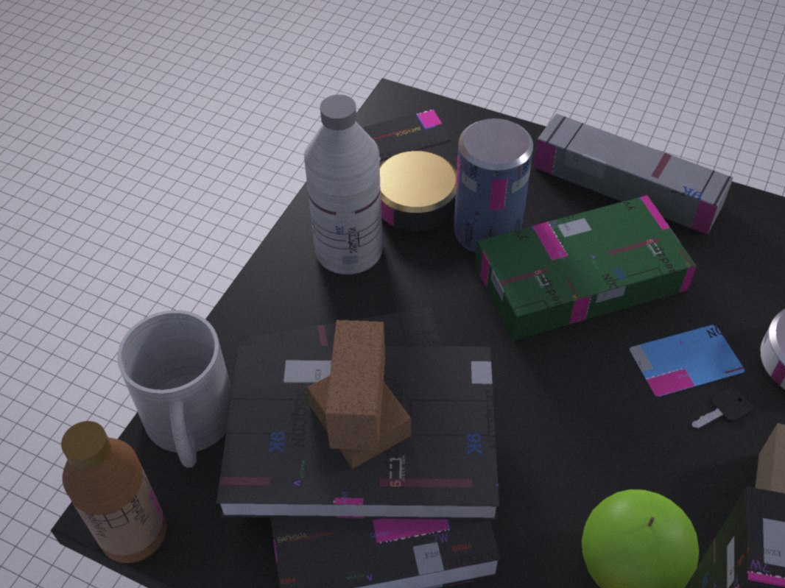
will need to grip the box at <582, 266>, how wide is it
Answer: 10 centimetres
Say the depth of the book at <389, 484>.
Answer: 71.6 centimetres
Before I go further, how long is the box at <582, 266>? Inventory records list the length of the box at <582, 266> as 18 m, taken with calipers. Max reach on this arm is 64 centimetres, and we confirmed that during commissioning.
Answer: About 18.2 centimetres, going by the photo. Is 18 m a typo?
